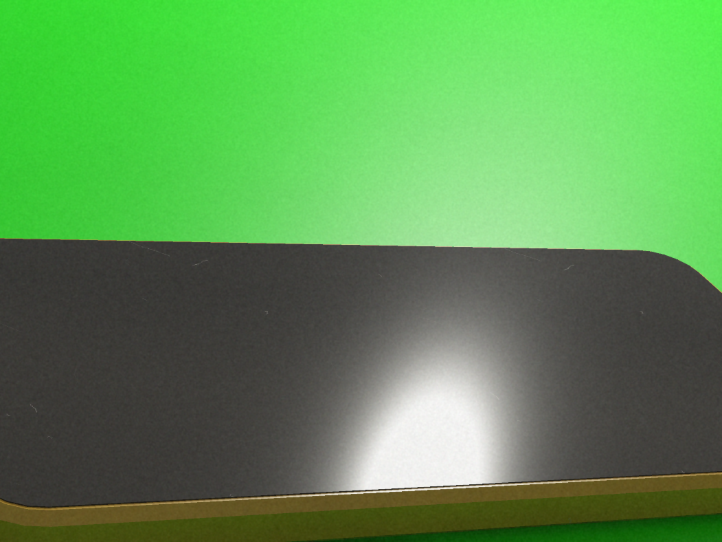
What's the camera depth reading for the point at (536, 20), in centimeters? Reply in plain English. I'd say 48.3 centimeters.
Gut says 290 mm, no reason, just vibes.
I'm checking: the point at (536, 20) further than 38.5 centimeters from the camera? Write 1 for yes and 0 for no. 1
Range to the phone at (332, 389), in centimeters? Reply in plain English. 24.8 centimeters or so.
